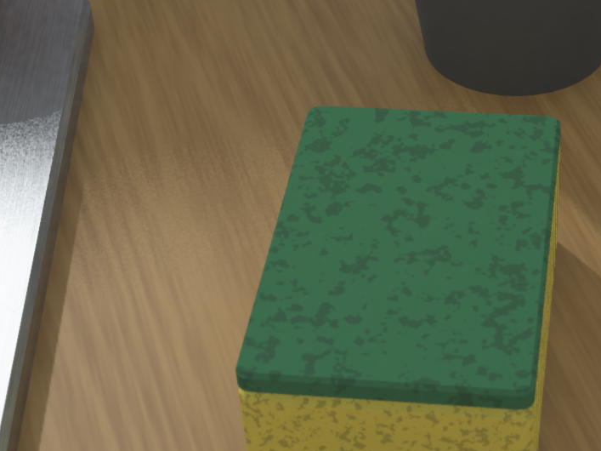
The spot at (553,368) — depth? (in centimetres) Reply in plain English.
The spot at (553,368) has a depth from the camera of 42.4 cm.
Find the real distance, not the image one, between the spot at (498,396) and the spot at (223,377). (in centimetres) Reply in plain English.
The distance from the spot at (498,396) to the spot at (223,377) is 9 cm.
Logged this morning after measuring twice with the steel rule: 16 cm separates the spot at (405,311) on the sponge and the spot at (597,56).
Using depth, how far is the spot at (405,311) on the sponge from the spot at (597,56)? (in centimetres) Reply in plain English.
The Euclidean distance from the spot at (405,311) on the sponge to the spot at (597,56) measures 16 cm.
